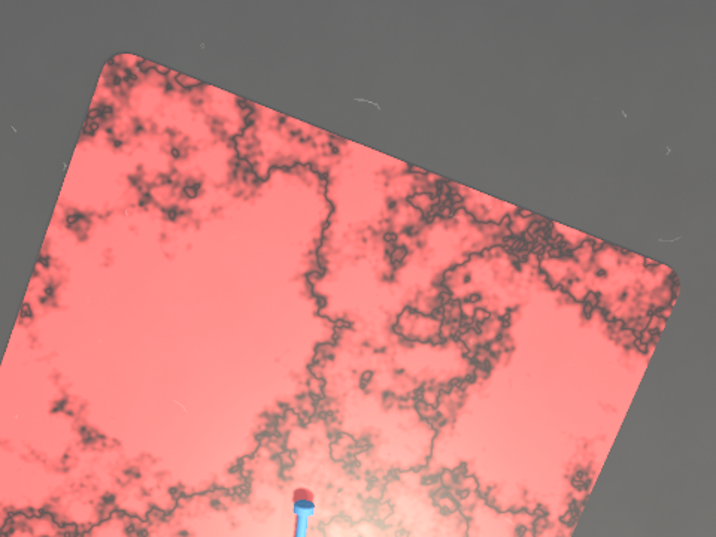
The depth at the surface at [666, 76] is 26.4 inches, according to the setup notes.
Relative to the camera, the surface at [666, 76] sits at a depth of 26.4 inches.
